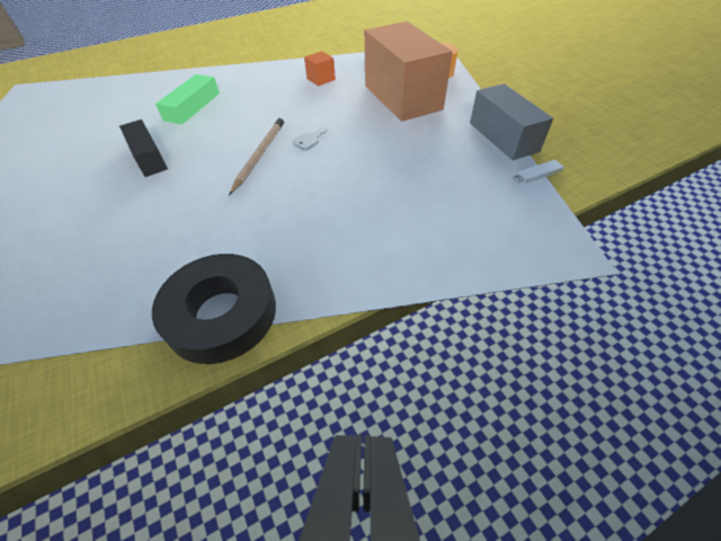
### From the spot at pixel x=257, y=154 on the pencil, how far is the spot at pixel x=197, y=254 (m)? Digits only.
0.116

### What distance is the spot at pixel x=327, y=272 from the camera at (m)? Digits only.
0.268

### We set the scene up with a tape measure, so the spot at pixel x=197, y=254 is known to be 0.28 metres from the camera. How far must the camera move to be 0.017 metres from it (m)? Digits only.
0.263

